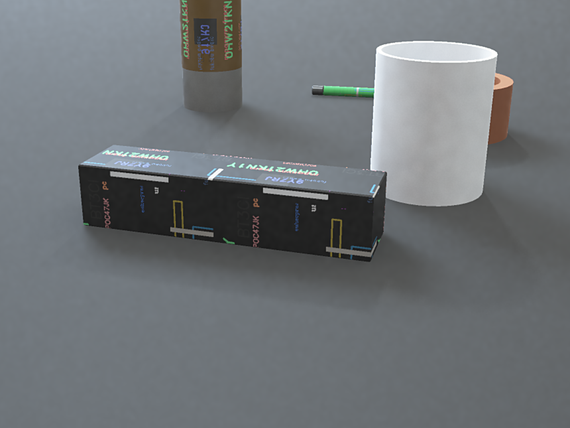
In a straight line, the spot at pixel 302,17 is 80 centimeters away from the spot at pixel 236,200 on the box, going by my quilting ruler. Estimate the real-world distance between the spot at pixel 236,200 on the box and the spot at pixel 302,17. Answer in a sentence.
The distance from the spot at pixel 236,200 on the box to the spot at pixel 302,17 is 80 centimeters.
